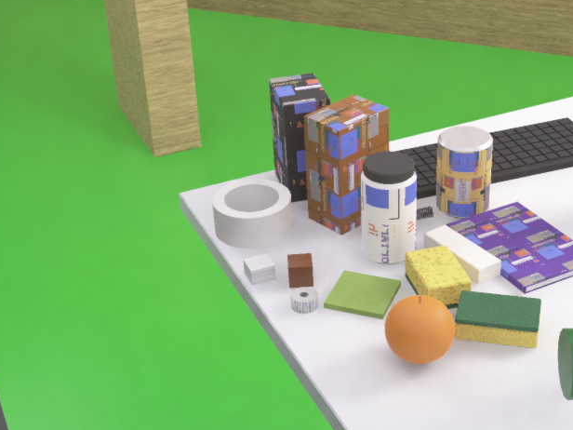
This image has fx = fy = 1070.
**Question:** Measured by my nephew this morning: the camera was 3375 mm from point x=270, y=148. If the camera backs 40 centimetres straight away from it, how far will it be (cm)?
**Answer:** It works out to 377.5 centimetres.

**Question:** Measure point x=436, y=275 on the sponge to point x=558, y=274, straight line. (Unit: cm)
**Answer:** It comes to 14.5 centimetres.

